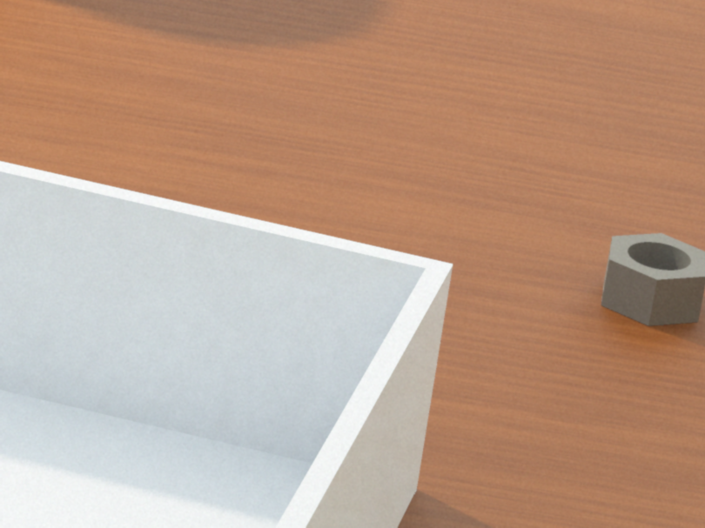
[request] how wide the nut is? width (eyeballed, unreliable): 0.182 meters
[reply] Somewhere near 0.026 meters.
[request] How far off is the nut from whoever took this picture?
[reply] I'd estimate 0.783 meters.
